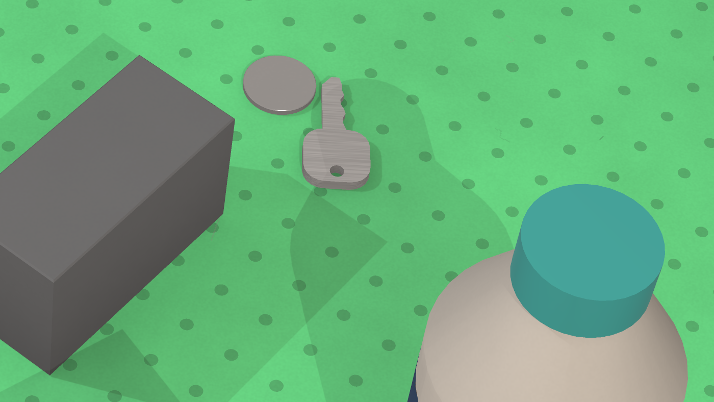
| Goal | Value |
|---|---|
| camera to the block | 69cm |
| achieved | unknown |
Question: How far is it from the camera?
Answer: 61.9cm

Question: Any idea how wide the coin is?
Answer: 2.1cm

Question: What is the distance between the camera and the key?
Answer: 68.9cm

